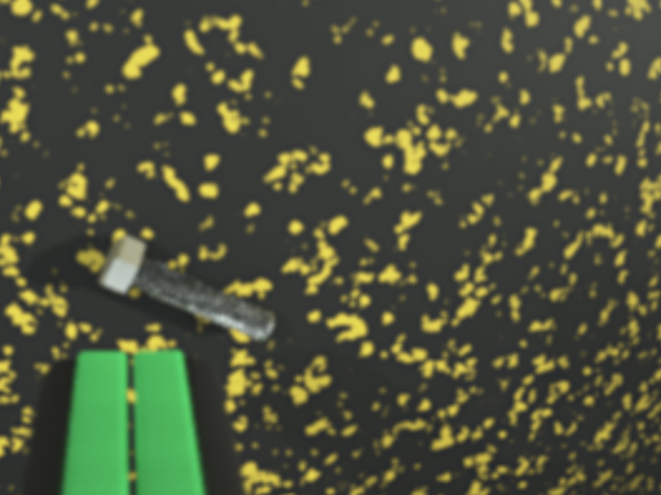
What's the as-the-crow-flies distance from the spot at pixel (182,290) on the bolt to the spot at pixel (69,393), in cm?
6.1
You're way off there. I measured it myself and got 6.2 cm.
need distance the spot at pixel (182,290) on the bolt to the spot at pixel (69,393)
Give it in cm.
6.2
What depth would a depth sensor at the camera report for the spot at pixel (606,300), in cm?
20.5
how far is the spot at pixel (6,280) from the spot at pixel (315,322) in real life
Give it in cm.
8.5
